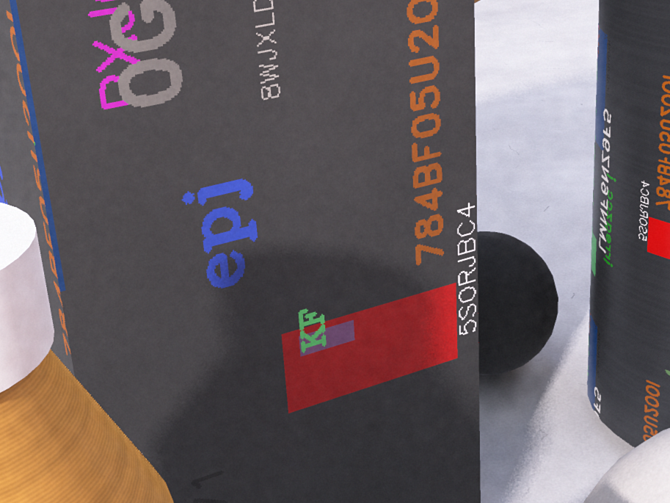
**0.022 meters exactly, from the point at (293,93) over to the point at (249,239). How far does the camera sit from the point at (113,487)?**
0.096 meters.

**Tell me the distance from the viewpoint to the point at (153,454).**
0.168 meters.

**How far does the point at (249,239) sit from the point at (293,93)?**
0.022 meters.

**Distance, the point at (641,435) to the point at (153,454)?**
0.096 meters.

